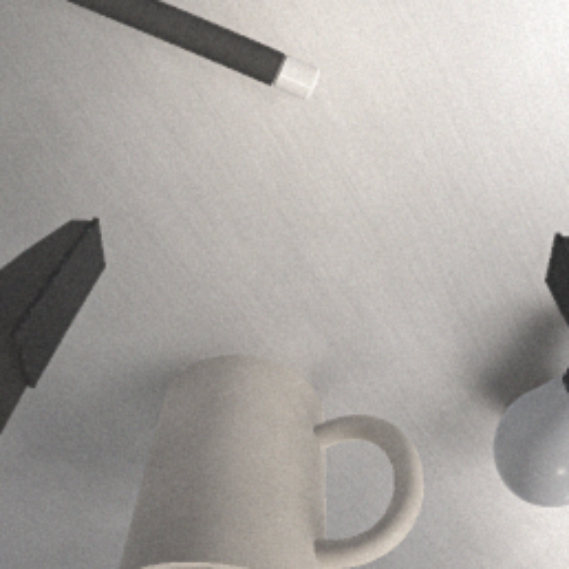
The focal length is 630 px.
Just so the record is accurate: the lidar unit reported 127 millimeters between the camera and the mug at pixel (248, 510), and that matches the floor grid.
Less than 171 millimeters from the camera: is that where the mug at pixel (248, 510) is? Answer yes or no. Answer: yes
